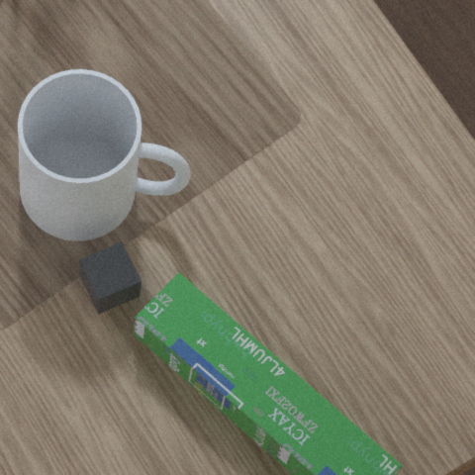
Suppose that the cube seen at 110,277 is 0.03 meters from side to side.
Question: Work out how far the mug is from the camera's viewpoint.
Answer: ~1.33 meters.

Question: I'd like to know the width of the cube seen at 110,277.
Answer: 0.03 meters.

